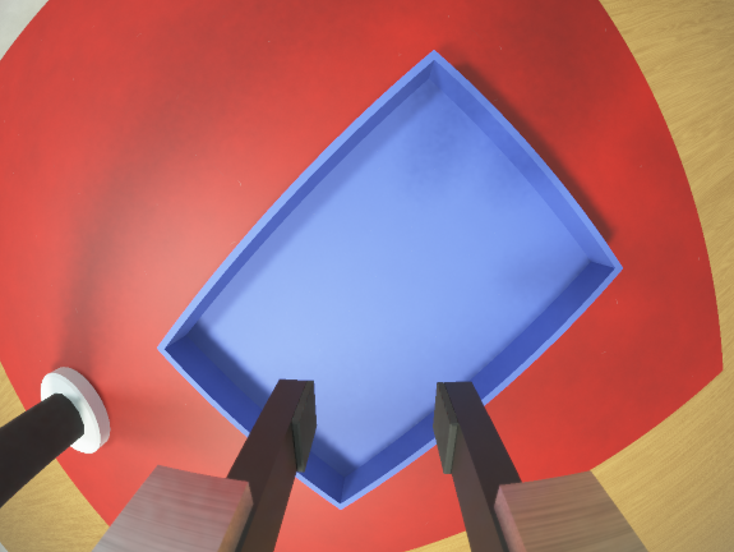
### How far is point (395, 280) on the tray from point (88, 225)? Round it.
10 in.

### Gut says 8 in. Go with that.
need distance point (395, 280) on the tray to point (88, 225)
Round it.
10 in.

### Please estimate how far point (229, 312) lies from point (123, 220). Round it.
5 in.

